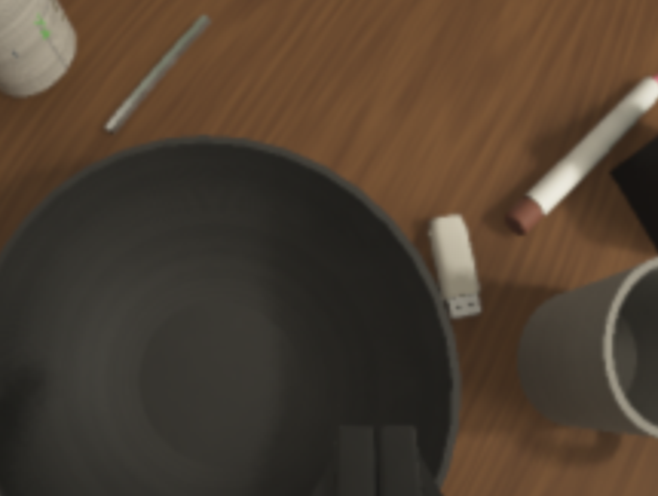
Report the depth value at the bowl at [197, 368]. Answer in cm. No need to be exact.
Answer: The depth is 24 centimeters.
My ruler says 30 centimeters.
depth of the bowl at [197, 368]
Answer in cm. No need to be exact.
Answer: The depth is 30 centimeters.
